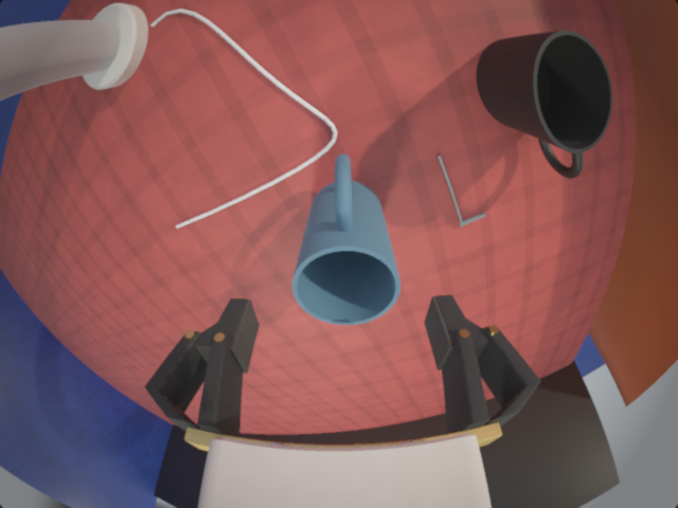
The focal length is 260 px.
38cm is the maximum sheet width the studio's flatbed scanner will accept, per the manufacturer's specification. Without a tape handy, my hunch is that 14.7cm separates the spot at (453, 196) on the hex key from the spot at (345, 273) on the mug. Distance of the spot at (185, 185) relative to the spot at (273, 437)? 83cm.
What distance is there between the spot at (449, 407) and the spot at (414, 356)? 32.6cm.
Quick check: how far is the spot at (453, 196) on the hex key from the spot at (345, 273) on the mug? 12.4cm.
